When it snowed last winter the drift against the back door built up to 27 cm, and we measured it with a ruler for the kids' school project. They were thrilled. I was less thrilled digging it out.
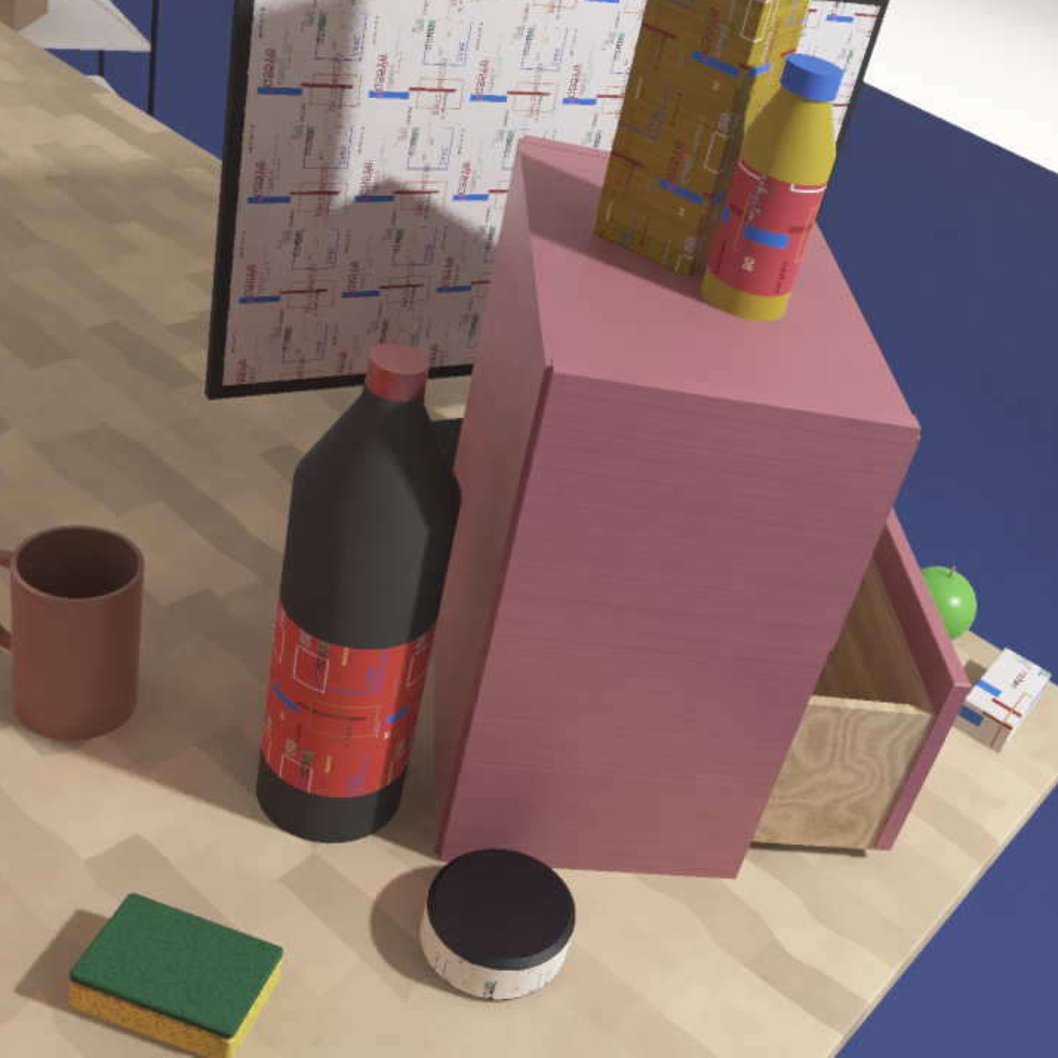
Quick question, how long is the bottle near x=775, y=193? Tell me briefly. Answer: around 13.8 cm
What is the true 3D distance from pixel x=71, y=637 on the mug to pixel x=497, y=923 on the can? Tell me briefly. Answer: Around 29.4 cm.
